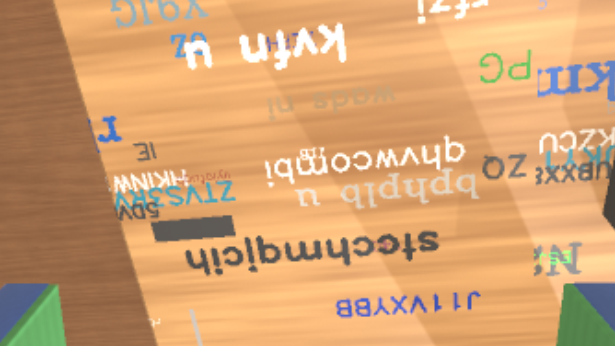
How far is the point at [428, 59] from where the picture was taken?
About 20.7 cm
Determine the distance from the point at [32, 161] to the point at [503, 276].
About 107.3 cm
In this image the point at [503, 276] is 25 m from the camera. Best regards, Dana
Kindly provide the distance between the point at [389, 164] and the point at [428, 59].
About 4.3 cm
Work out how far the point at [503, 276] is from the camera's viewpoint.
25 m can't be right. It looks like about 24.6 cm.
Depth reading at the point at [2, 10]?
About 99.2 cm
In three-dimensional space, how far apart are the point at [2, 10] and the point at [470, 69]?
About 101.1 cm
